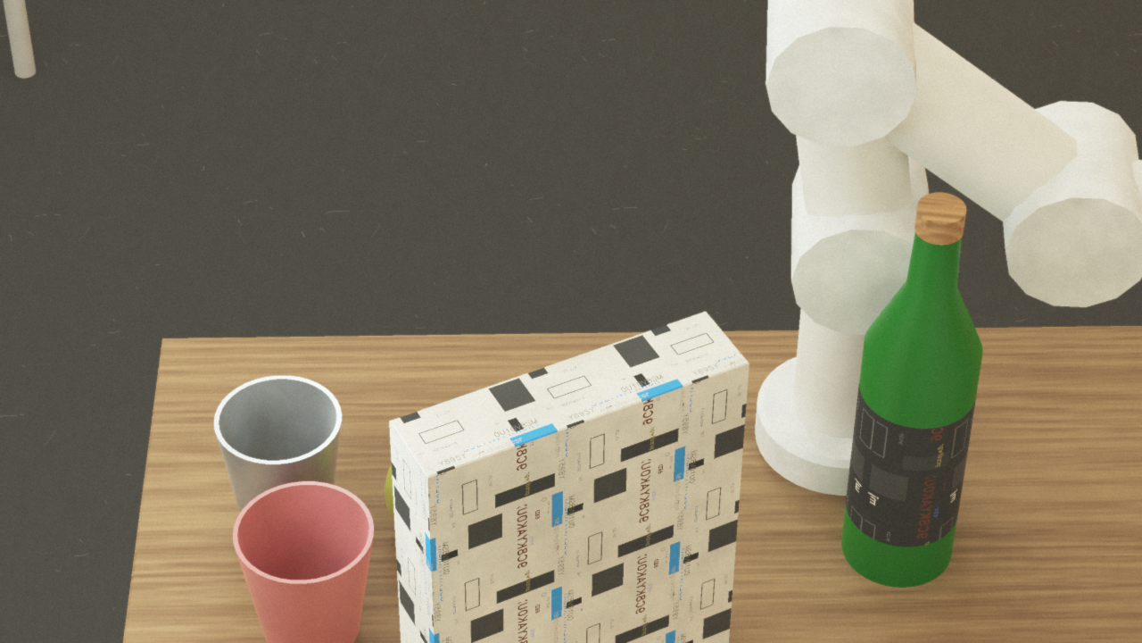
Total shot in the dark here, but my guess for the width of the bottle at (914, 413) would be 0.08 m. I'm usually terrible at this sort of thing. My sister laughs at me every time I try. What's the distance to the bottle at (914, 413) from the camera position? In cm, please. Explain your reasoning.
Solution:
Physical size ≈ 7.4 cm
Opposite edges: (859, 381), (975, 398)
Size in pixels = √((975 - 859)² + (398 - 381)²) = 117 px
Focal length ≈ 2610 px
Depth = focal length × physical size / size in pixels = 2610 × 7.4 / 117 = 165.1 cm
